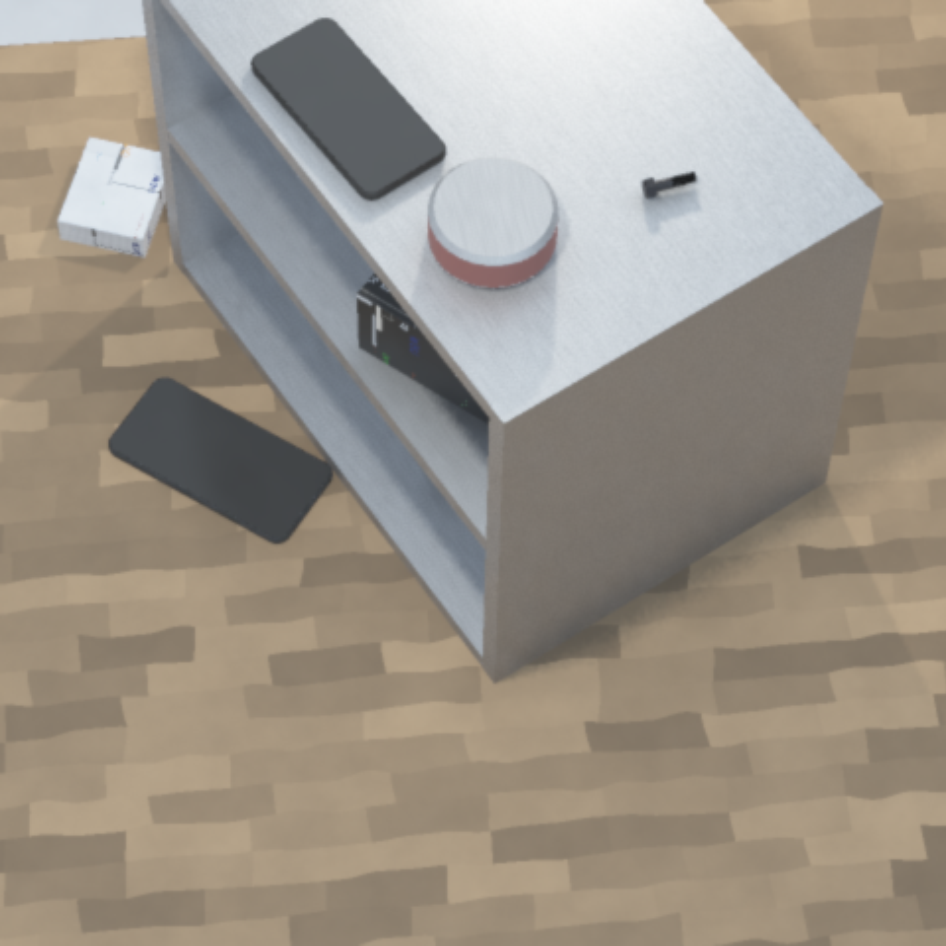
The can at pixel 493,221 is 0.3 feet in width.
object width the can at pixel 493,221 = 0.3 feet
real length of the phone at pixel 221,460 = 0.6 feet
